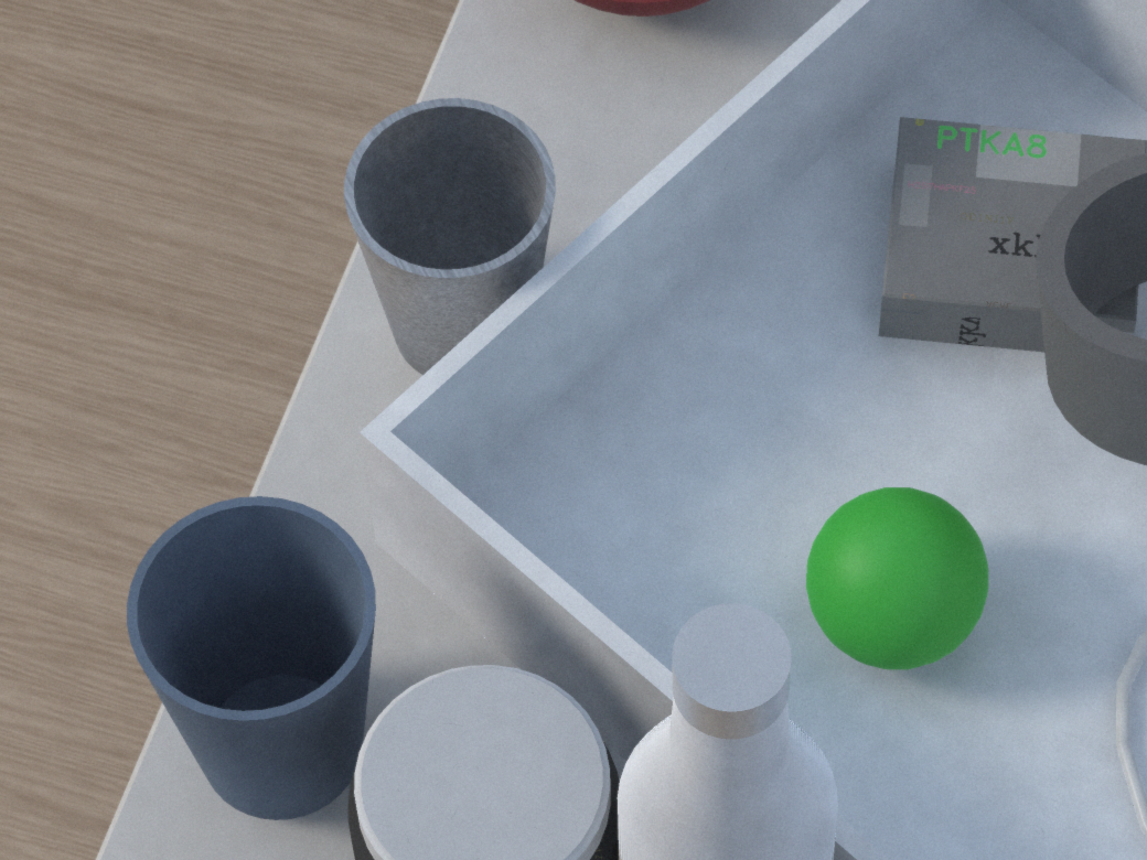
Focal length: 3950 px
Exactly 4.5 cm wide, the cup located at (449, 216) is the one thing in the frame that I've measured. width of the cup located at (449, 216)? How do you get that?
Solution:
Real span = 4.5 cm (from the question)
Answer: 4.5 cm
